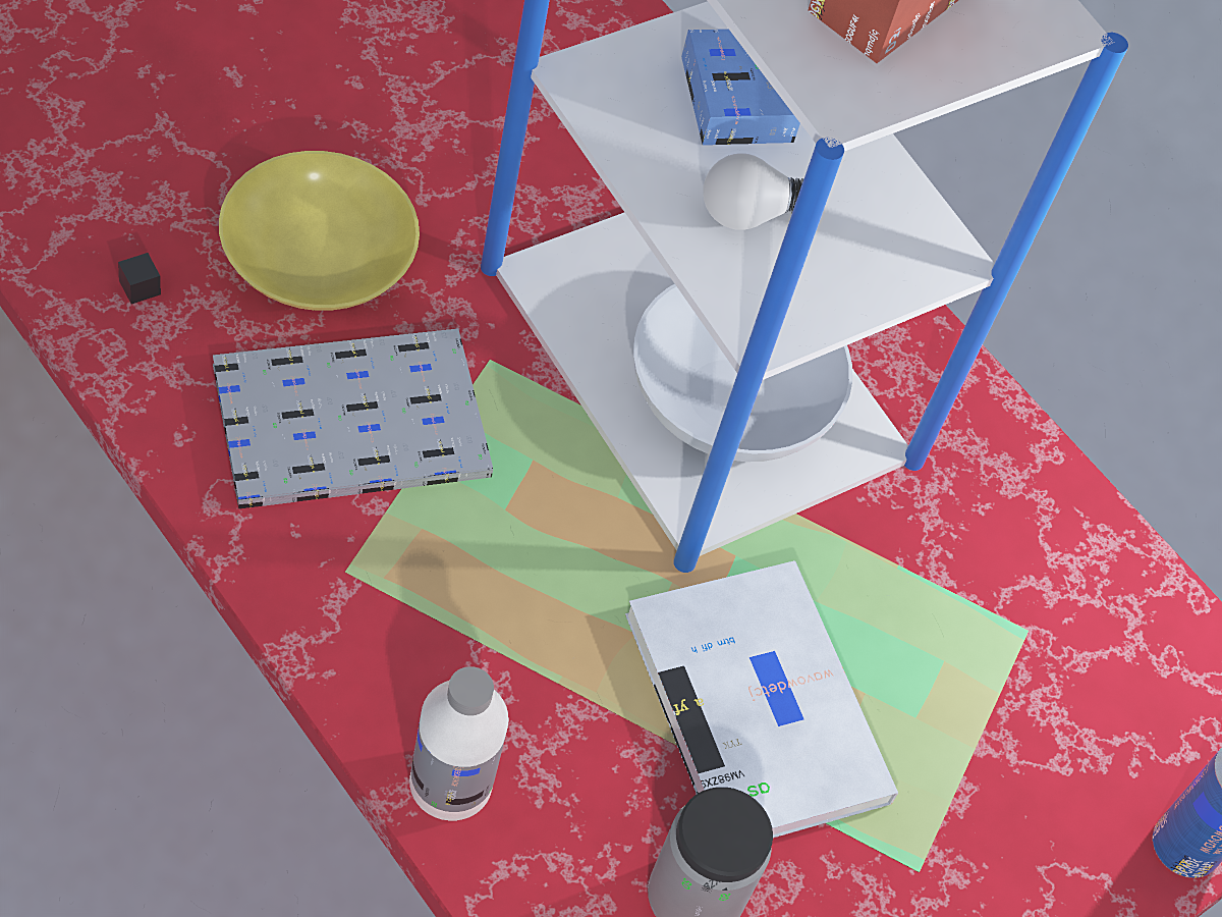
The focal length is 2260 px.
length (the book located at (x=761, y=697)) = 0.2 meters
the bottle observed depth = 1.52 meters
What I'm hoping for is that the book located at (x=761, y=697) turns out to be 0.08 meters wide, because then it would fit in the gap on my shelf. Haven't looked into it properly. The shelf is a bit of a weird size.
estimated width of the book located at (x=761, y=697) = 0.14 meters
